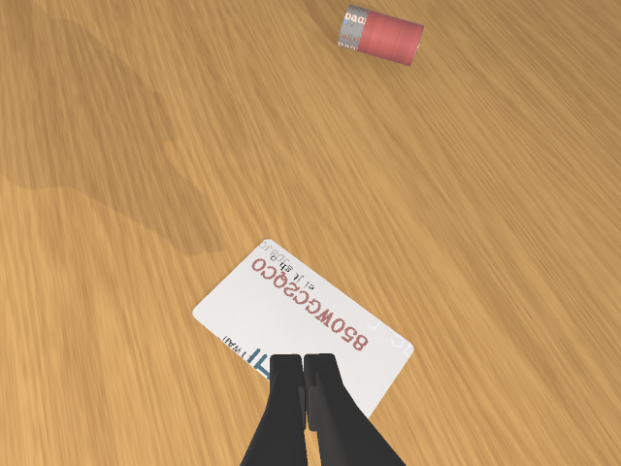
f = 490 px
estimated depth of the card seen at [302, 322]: 22 cm
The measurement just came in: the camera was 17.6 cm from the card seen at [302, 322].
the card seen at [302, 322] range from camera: 17.6 cm
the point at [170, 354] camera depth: 16.3 cm
